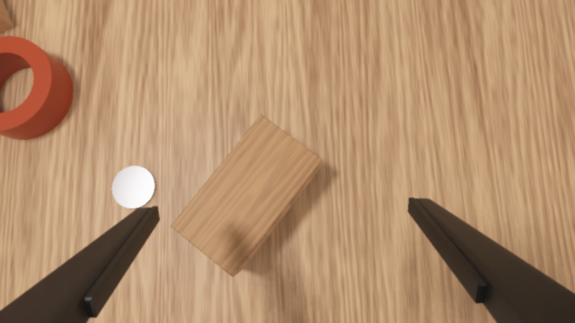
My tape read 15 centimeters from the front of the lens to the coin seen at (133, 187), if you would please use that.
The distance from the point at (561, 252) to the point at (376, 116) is 9 centimeters.
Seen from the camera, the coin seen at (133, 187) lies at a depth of 15 centimeters.
